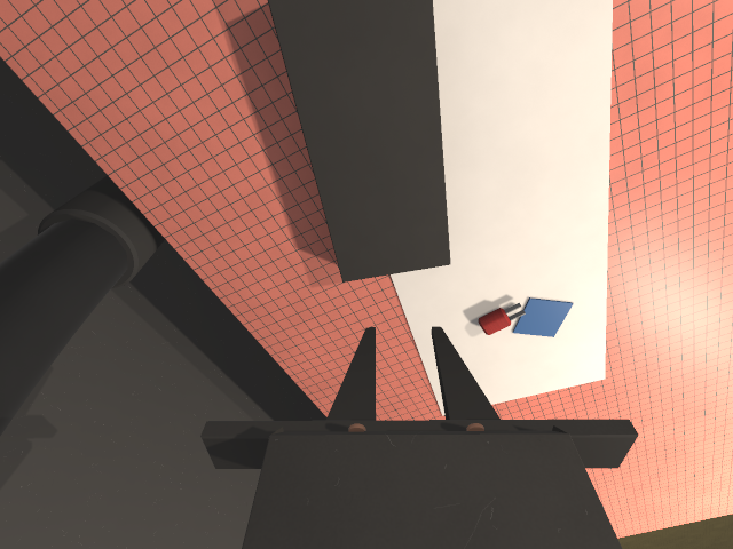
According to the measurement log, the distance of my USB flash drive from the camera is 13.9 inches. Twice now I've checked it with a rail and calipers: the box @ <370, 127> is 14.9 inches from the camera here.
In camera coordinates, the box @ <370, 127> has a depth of 14.9 inches.
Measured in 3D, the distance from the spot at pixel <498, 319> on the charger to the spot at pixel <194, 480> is 24.8 inches.
